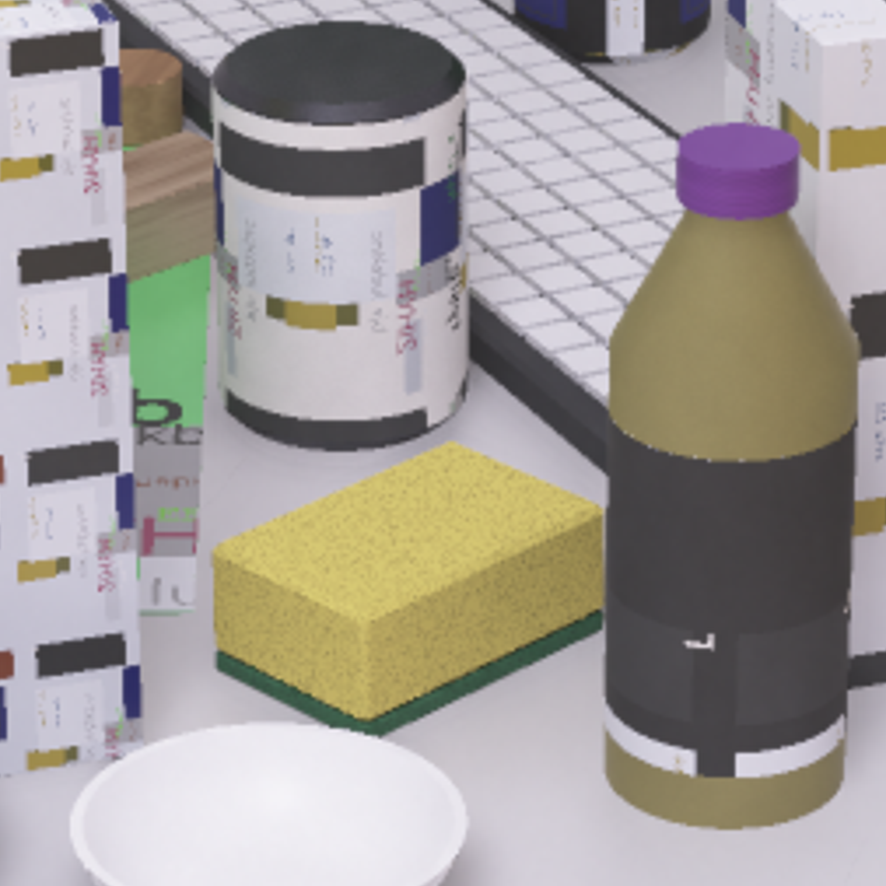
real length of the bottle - 0.18m.
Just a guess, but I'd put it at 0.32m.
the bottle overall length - 0.18m.
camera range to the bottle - 1.21m.
